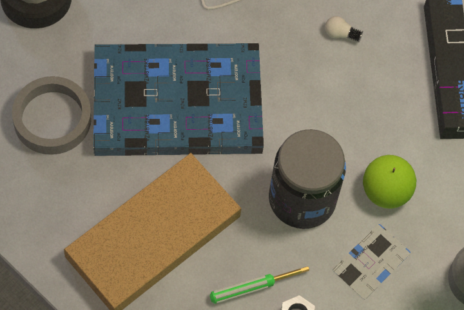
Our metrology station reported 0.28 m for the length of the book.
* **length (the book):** 0.28 m
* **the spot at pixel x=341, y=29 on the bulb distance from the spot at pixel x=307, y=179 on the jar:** 0.37 m
